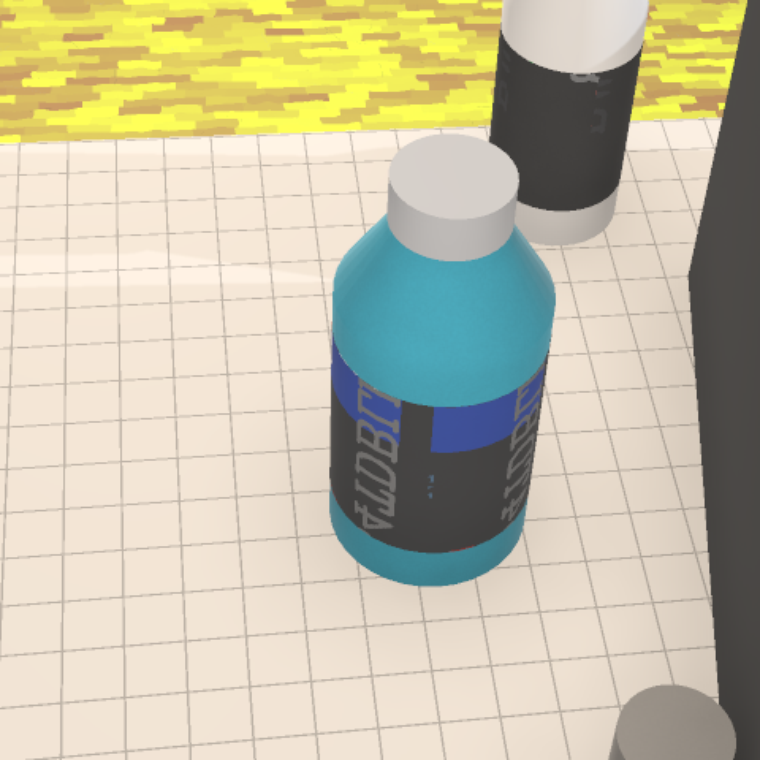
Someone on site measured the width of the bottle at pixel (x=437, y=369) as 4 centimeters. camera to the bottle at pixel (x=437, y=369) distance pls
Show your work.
Real size: about 4.0 cm, as given
Edge pixels: (331, 357), (546, 363)
Size in the image = sqrt((546 - 331)^2 + (363 - 357)^2) = 215 px
Focal length: about 1790 px
Distance = focal length * real size / size in the image = 1790 * 4.0 / 215 = 33.3 cm
